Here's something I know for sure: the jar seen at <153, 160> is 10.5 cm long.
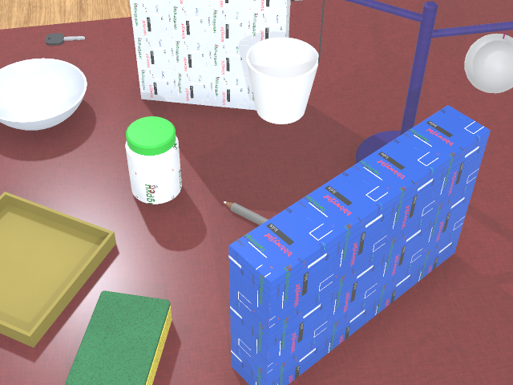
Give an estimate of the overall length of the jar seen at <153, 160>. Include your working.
True span ≈ 10.5 cm (given)
There's nothing to calculate: the length is 10.5 cm.
